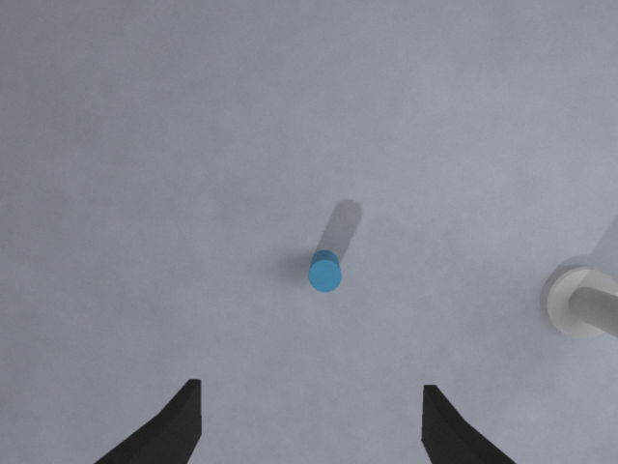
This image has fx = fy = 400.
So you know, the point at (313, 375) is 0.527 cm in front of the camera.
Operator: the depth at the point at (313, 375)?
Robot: It looks closer to 0.527 meters, so I'd double-check that 0.527 cm.
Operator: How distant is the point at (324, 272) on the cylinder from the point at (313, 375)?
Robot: It comes to 0.175 meters.
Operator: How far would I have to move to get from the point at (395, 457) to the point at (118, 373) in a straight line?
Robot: Roughly 0.387 meters in a straight line.
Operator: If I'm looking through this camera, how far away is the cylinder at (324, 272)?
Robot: 0.431 meters.
